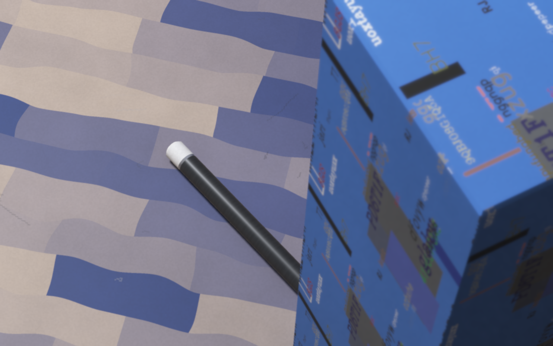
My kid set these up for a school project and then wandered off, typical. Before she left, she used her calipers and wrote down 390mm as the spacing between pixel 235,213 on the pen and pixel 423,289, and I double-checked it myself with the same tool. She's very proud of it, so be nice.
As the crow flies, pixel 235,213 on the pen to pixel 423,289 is 390mm.
